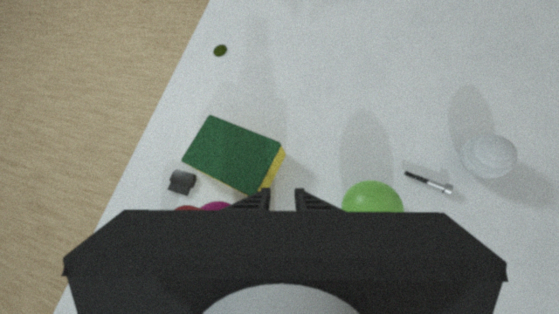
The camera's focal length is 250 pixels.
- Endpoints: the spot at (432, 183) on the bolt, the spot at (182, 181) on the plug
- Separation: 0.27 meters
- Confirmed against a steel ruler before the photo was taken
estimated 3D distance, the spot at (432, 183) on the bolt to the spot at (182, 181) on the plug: 0.27 meters
